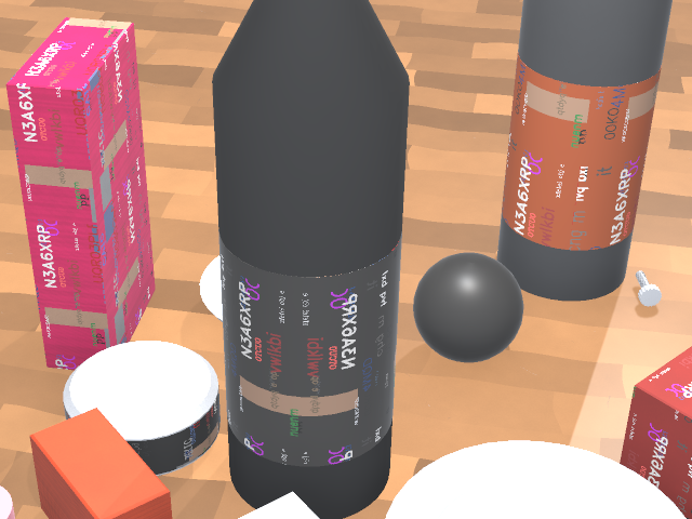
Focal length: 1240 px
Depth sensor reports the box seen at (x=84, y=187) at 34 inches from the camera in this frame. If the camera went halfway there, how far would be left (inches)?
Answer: That would be 17 inches.
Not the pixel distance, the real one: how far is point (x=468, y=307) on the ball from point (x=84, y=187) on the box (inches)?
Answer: A string stretched from point (x=468, y=307) on the ball to point (x=84, y=187) on the box would measure 11.5 inches.
